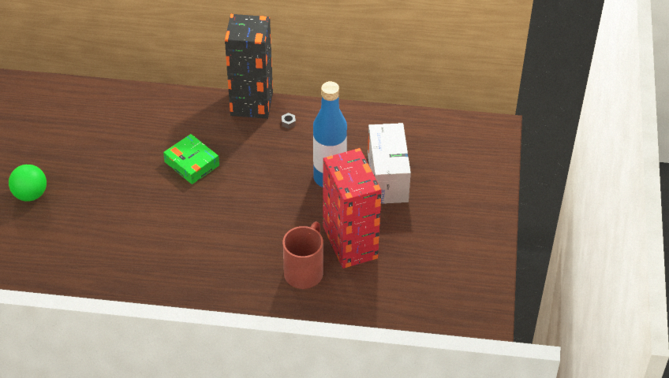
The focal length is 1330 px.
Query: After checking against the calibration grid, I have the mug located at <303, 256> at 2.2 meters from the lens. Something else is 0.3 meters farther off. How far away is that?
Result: 2.5 meters
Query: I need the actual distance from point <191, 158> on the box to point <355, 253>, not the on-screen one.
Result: roughly 0.37 meters
